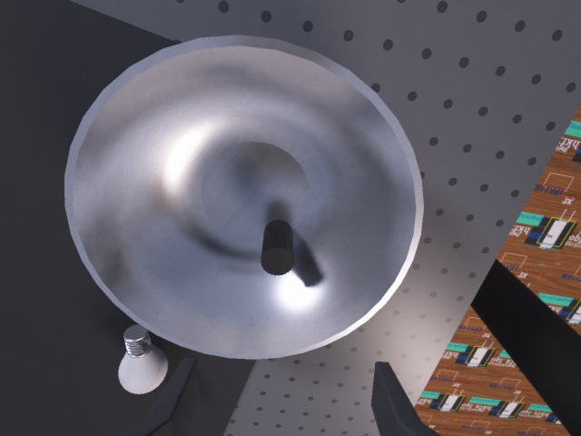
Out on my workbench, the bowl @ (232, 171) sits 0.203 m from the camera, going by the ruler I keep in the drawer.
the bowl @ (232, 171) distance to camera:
0.203 m
